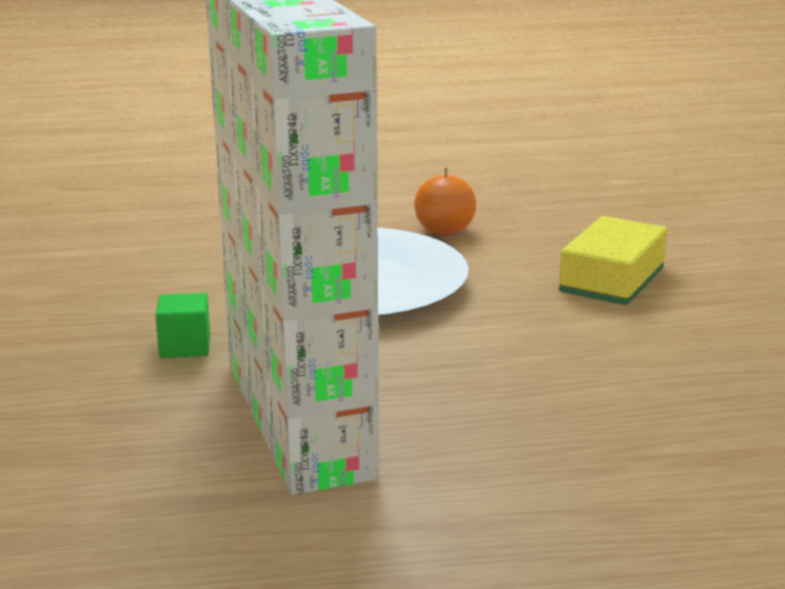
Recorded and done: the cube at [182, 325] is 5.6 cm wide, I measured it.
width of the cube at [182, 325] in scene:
5.6 cm
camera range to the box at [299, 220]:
96.1 cm
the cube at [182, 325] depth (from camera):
129.8 cm
